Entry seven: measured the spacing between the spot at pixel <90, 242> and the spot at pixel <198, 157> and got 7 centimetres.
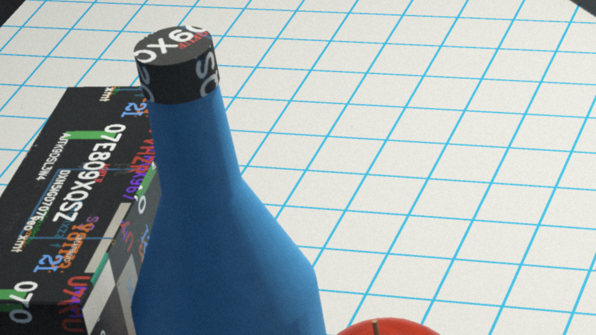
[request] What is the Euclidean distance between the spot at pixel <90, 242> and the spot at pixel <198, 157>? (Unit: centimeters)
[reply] From the spot at pixel <90, 242> to the spot at pixel <198, 157> it is 7 centimetres.
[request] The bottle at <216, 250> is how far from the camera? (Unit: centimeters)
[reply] Relative to the camera, the bottle at <216, 250> sits at a depth of 62 centimetres.
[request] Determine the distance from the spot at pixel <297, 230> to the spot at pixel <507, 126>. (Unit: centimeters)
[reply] Straight-line distance, the spot at pixel <297, 230> to the spot at pixel <507, 126>: 12 centimetres.
